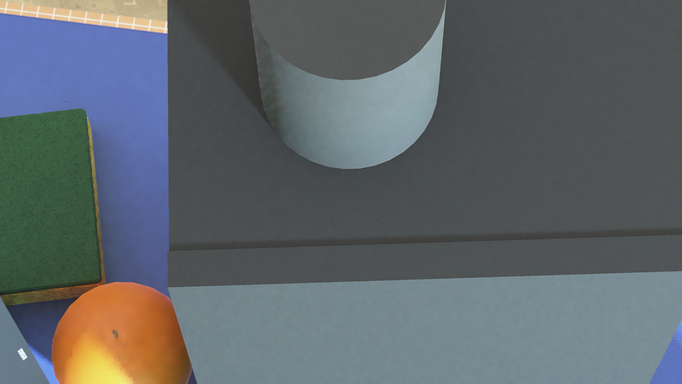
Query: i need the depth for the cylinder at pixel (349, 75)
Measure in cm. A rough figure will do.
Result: 71
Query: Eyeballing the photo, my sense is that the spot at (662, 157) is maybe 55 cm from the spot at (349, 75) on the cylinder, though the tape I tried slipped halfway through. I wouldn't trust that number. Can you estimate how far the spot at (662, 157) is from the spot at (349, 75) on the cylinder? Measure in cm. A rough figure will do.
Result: 14
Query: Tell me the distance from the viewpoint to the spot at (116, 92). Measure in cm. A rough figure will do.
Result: 134
